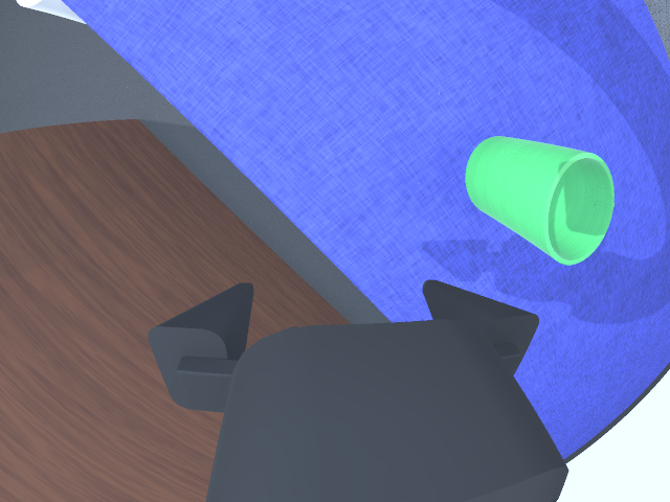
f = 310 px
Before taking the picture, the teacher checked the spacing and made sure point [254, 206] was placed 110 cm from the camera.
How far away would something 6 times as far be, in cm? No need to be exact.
660 cm
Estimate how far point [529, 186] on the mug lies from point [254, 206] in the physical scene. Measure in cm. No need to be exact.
Approximately 104 cm
